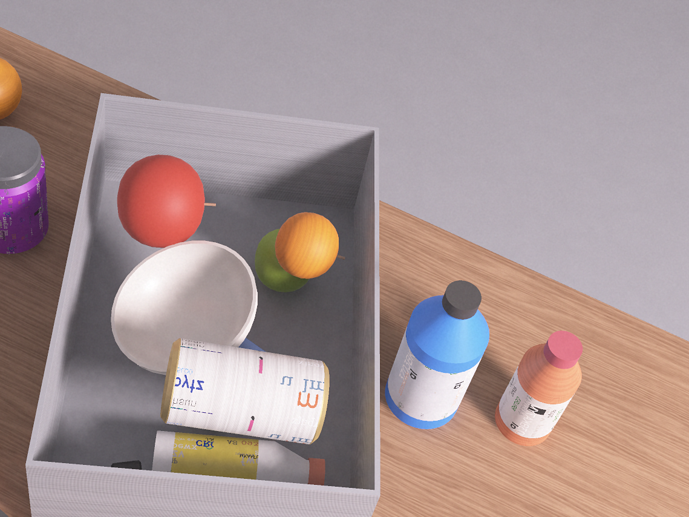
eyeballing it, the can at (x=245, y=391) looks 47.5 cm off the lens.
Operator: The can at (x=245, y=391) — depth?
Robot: 87.6 cm
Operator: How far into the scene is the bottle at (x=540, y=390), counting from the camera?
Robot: 98.7 cm
